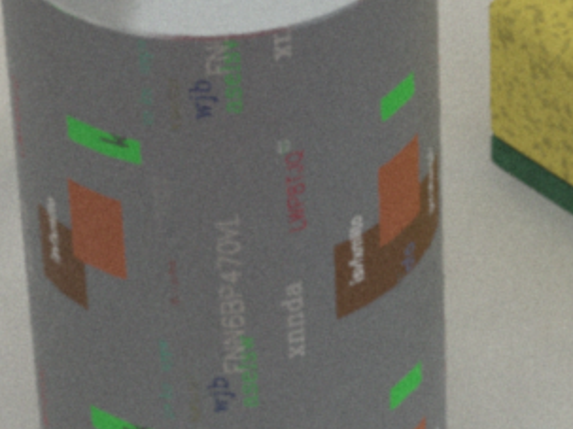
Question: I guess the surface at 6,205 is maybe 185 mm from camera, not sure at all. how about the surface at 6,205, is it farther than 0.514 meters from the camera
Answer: Yes.

